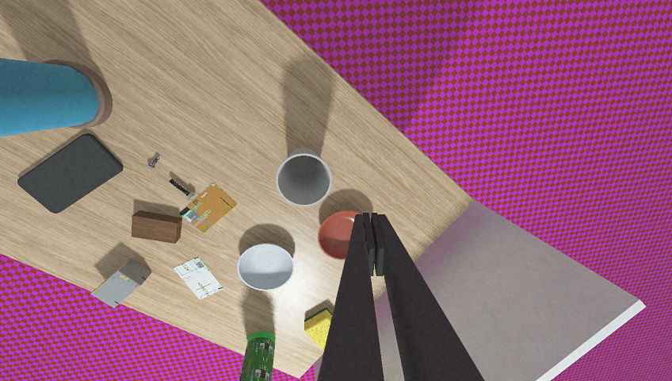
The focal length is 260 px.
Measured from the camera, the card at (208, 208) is 456 mm away.
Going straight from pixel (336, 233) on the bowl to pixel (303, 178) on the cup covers 131 mm.
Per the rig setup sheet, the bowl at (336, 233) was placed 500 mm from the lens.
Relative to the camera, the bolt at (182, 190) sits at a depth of 428 mm.
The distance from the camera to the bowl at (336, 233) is 500 mm.
